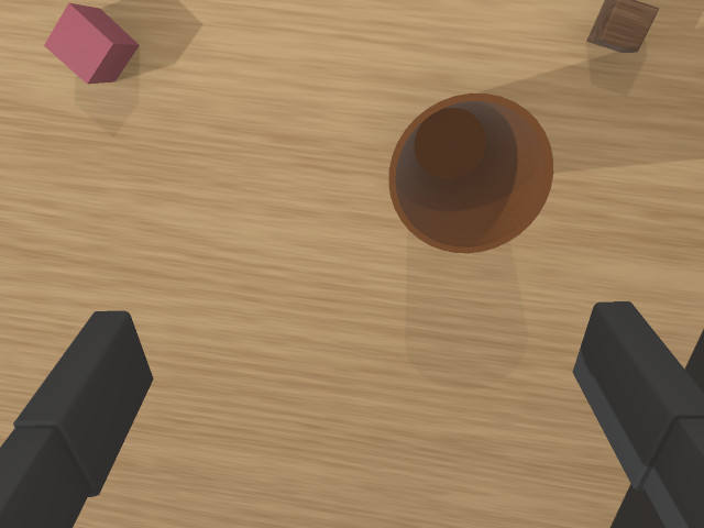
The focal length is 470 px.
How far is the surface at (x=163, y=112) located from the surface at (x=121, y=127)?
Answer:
Straight-line distance, the surface at (x=163, y=112) to the surface at (x=121, y=127): 0.031 m.
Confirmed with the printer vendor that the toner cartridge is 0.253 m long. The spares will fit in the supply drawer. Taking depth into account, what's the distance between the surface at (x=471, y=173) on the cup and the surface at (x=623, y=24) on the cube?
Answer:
Straight-line distance, the surface at (x=471, y=173) on the cup to the surface at (x=623, y=24) on the cube: 0.105 m.
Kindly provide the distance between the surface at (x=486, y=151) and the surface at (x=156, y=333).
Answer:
The distance from the surface at (x=486, y=151) to the surface at (x=156, y=333) is 0.276 m.
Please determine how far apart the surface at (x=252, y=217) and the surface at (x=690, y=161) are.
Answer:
As the crow flies, the surface at (x=252, y=217) to the surface at (x=690, y=161) is 0.274 m.
